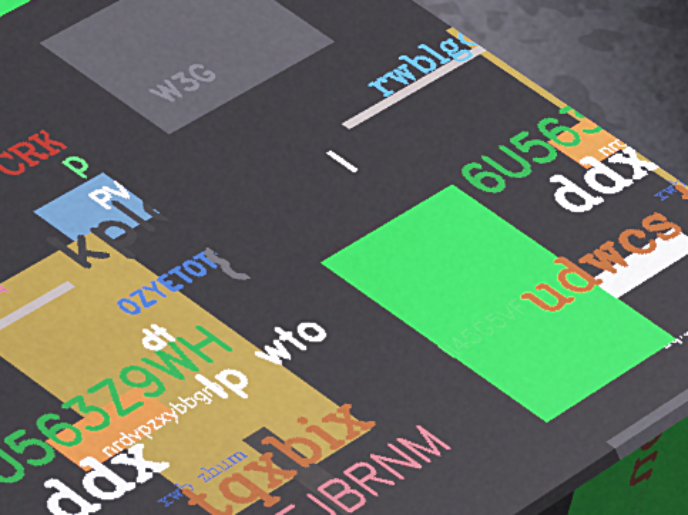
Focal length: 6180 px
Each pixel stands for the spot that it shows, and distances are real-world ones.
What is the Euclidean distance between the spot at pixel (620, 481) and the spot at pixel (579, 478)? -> I get 0.7 centimetres.
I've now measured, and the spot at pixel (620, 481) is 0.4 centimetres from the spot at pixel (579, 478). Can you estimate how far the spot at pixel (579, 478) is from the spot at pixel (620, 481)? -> I'll go with the given 0.4 centimetres.
